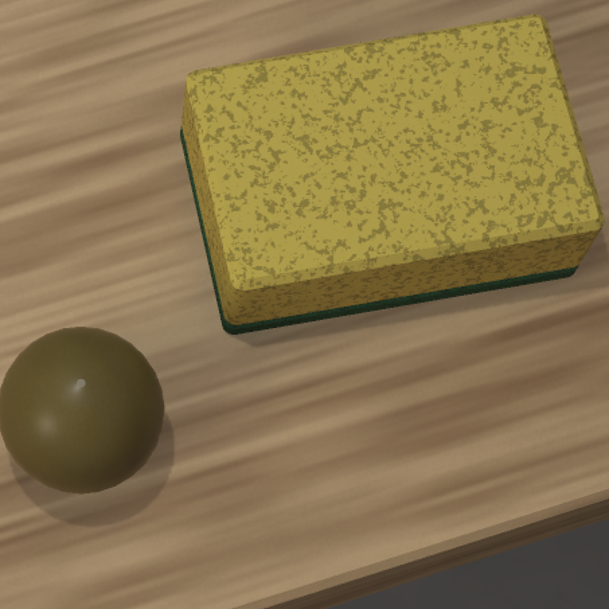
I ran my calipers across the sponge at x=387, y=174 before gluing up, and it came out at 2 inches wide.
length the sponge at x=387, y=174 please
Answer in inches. 2.9
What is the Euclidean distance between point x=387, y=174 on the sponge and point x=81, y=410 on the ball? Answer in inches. 2.9
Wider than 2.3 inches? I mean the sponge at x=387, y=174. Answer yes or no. No.
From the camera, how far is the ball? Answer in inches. 14.3
